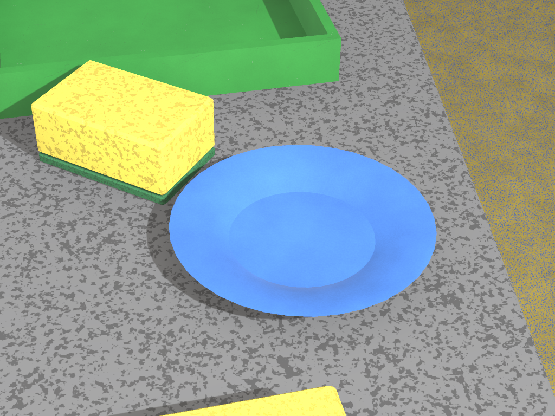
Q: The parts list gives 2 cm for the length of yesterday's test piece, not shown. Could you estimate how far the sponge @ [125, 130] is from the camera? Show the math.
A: Physical size ~ 10.5 cm
Edge pixels: (32, 103), (210, 158)
Size in pixels = sqrt((210 - 32)**2 + (158 - 103)**2) = 186 px
Focal length ~ 1030 px
Distance = focal length * physical size / size in pixels = 1030 * 10.5 / 186 = 58.1 cm
